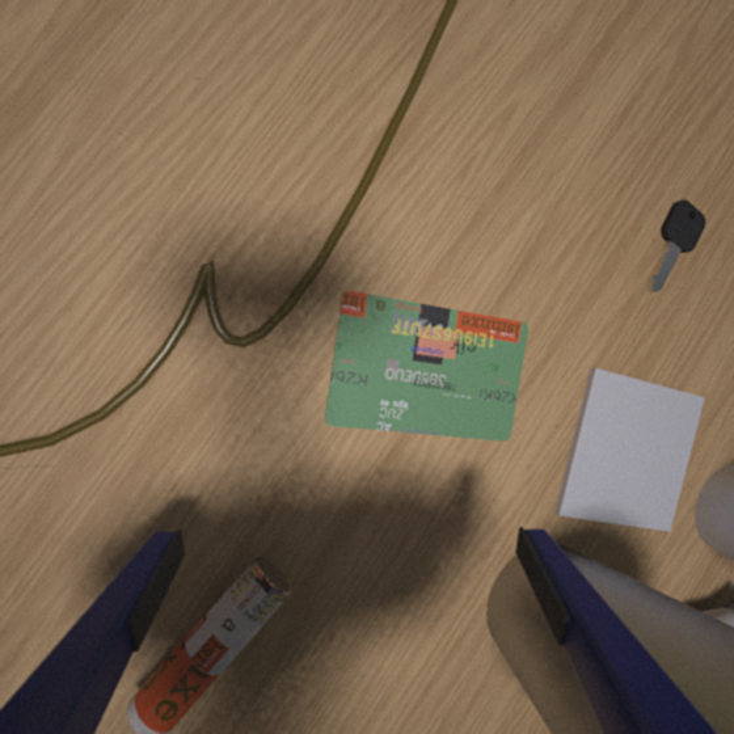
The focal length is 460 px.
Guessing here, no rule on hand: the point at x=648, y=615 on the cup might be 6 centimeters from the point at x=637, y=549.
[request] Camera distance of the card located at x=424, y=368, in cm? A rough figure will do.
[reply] 19
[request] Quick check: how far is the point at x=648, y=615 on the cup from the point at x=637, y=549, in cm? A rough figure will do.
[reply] 9
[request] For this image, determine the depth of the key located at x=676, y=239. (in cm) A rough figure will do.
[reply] 22
